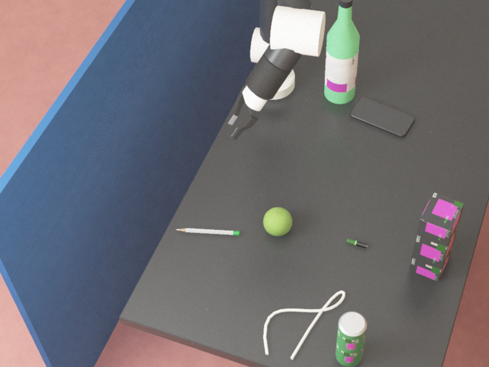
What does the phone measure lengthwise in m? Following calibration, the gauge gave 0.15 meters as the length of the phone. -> 0.15 meters
